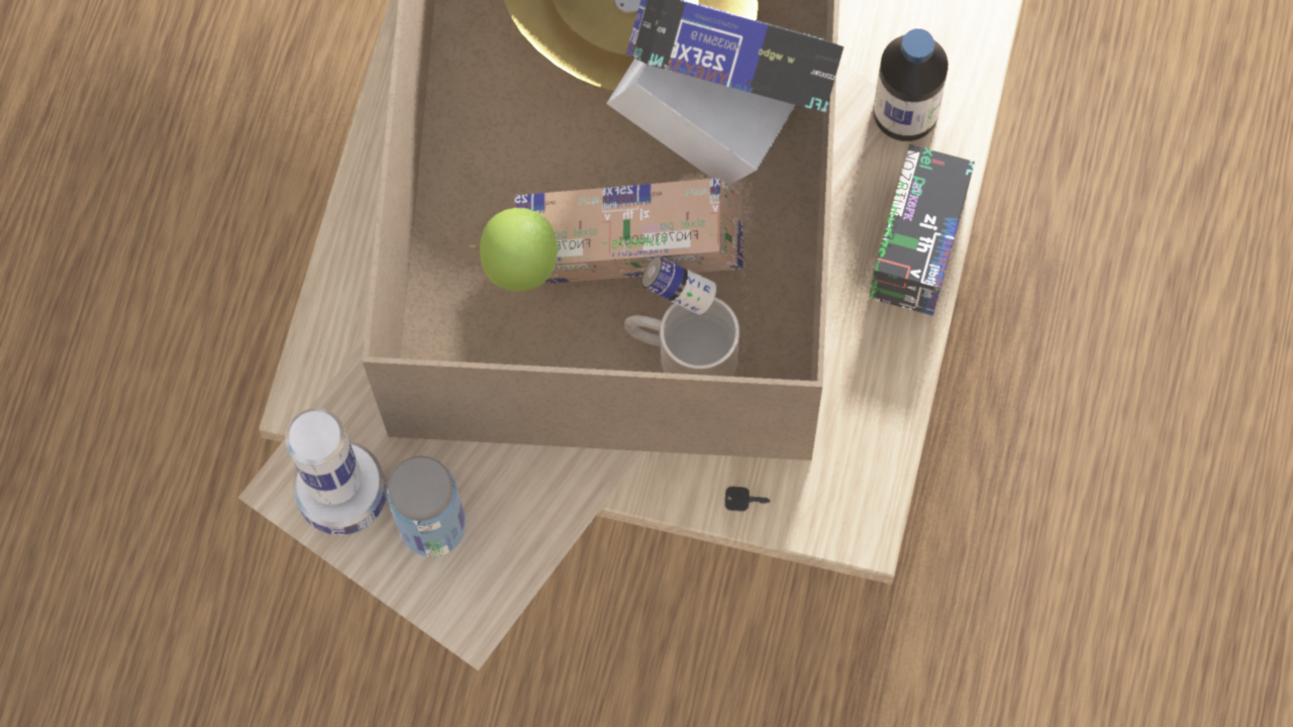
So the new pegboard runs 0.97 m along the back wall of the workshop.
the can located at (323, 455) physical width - 0.05 m
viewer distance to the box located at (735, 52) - 2.42 m
